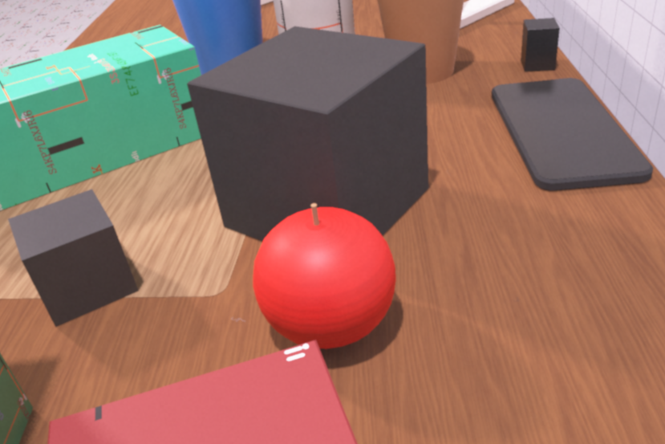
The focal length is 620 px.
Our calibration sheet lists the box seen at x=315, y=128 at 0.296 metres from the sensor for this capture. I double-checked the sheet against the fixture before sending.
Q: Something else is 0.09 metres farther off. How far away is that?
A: 0.386 metres.
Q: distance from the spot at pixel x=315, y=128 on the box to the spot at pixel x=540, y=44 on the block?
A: 0.306 metres.
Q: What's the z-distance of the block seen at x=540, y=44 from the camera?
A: 0.519 metres.
